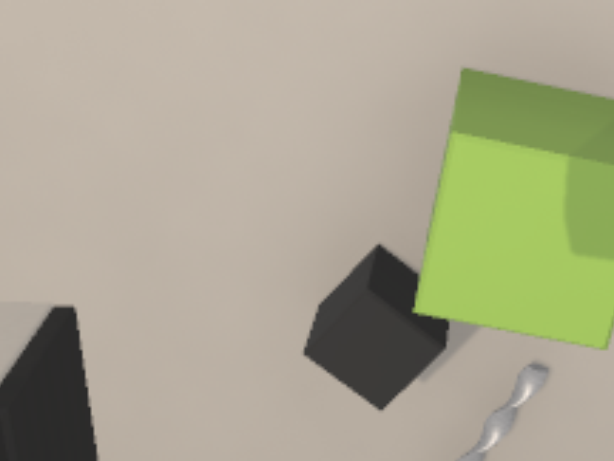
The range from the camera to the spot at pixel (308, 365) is 14.5 in.
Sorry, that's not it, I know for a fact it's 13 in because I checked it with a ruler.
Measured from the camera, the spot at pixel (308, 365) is 13 in away.
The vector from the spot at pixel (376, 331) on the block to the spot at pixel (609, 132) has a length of 3.1 in.
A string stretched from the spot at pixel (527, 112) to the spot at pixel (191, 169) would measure 3.7 in.
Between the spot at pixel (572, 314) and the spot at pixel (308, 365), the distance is 3.8 in.
